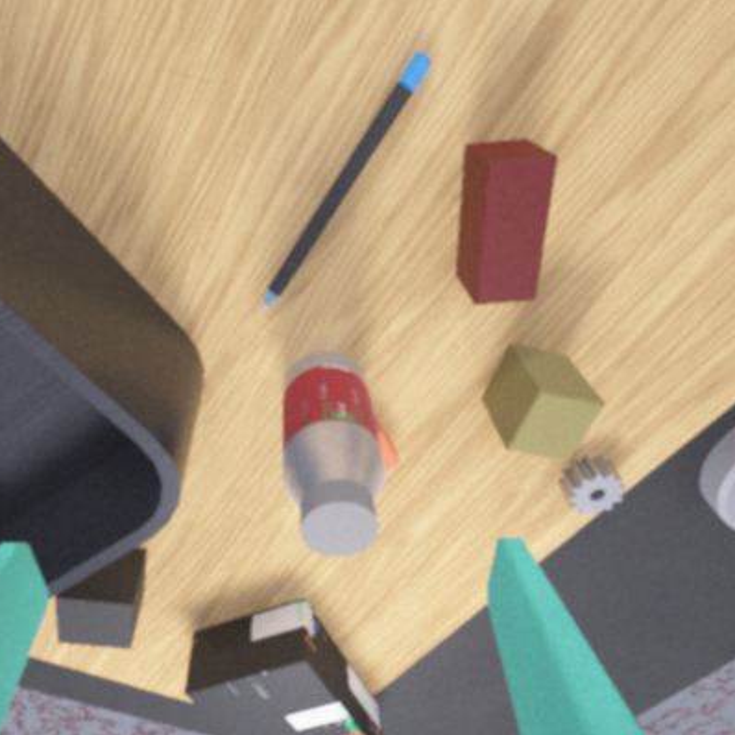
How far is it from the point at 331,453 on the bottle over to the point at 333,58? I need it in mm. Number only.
151

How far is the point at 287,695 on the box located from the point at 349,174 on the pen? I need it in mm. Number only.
321

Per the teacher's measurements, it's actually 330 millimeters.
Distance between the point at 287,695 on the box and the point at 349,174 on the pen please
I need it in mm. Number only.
330

